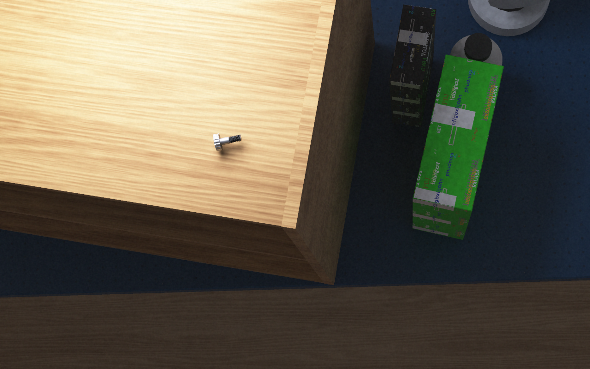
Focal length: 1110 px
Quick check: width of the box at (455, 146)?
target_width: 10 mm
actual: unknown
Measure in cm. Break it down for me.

Depth ≈ 116.4 cm
Endpoints: (426, 140), (484, 153)
Apparent size = sqrt((484 - 426)^2 + (153 - 140)^2) = 59 px
Physical size = depth * apparent size / focal length = 116.4 * 59 / 1110 = 6.2 cm
